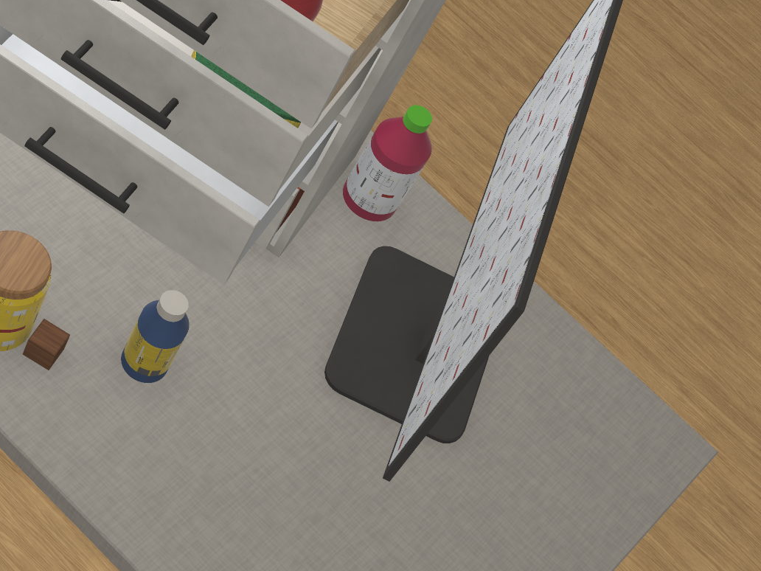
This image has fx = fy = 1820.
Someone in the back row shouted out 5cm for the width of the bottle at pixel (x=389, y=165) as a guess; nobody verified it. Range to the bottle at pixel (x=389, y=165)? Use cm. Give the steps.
True size ≈ 6.7 cm
Edges: (366, 146), (416, 177)
Size in the image = √((416 - 366)² + (177 - 146)²) = 59 px
Distance = focal length × true size / size in the image = 1820 × 6.7 / 59 = 206.7 cm
